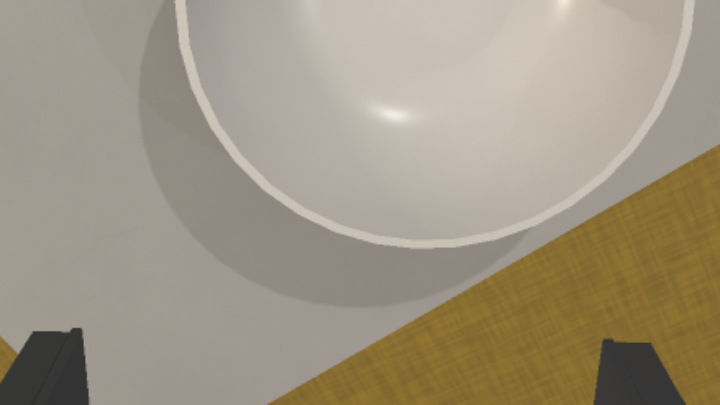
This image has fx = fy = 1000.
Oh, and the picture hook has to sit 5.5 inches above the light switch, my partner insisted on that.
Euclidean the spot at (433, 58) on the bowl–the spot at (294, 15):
2 inches
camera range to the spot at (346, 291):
15.2 inches
